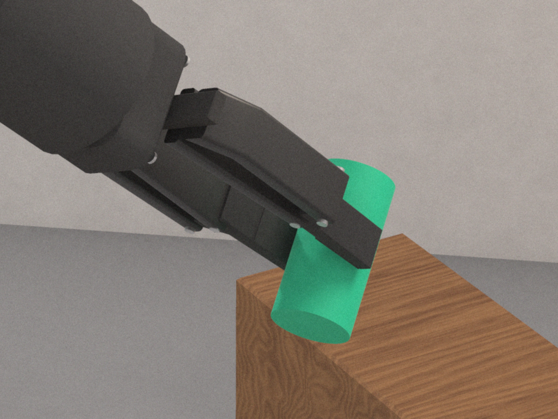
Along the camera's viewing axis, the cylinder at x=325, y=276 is 42.3 in out.
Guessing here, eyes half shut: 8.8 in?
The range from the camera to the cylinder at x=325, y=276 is 42.3 in.
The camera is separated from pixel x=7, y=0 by 36.7 in.
